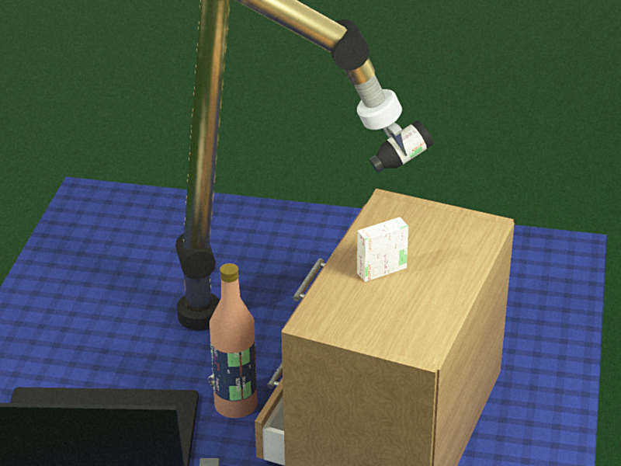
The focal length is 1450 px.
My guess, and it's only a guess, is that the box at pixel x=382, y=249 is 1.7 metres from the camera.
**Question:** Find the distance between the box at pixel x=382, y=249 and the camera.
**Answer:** 2.3 metres.

